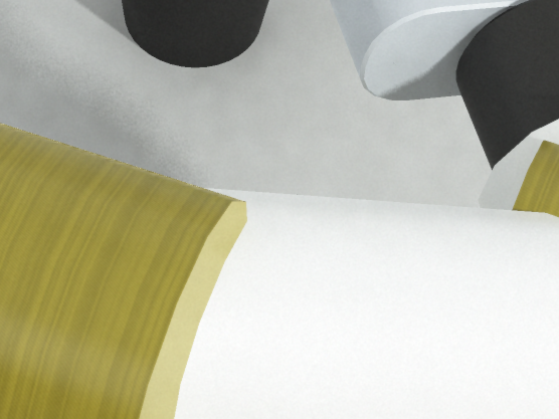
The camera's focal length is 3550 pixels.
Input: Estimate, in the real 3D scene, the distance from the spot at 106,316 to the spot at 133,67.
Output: 55.3 centimeters
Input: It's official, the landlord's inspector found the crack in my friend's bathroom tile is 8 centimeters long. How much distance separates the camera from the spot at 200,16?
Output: 145.6 centimeters
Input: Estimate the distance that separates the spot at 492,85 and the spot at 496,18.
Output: 2.4 centimeters
